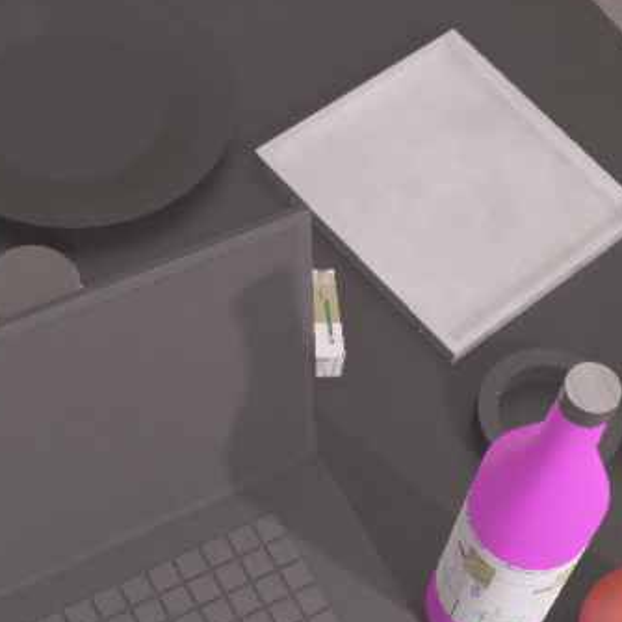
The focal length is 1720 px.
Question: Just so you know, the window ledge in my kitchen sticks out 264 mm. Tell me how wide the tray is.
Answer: about 224 mm

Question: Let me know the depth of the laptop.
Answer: about 1103 mm

